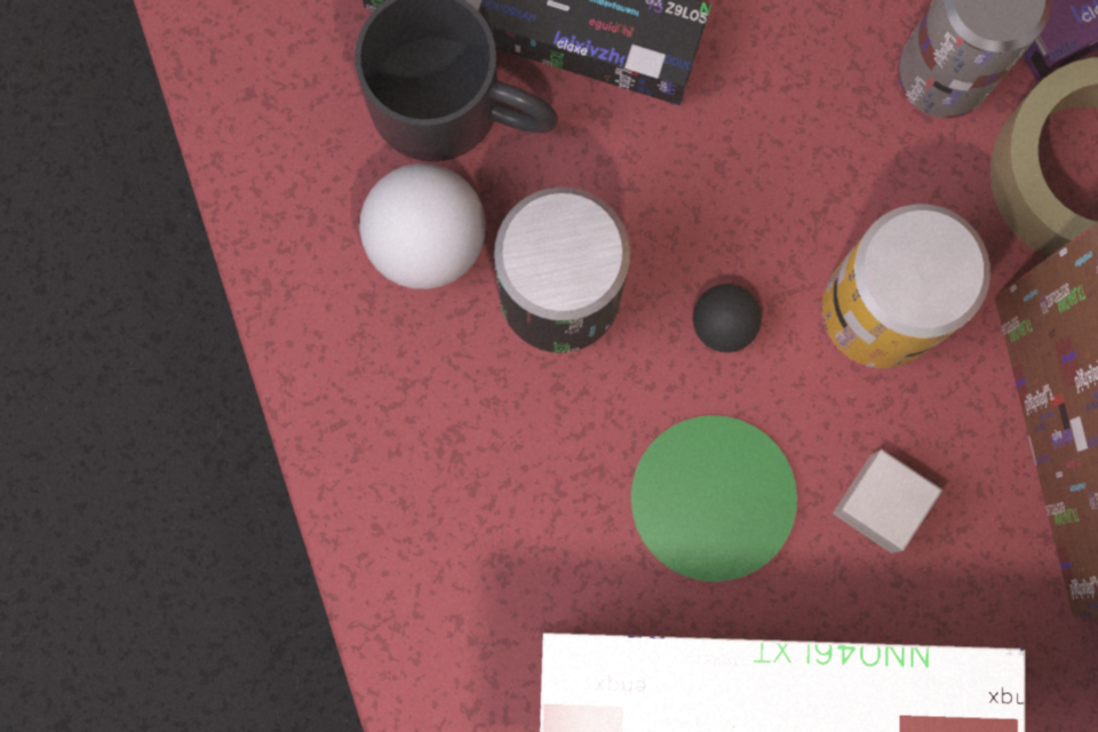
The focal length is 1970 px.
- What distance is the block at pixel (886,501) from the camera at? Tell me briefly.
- Roughly 1025 millimetres from the viewpoint.
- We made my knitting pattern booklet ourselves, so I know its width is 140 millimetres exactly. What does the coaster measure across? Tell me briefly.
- It's about 89 millimetres across.
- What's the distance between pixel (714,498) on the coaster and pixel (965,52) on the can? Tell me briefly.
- 268 millimetres
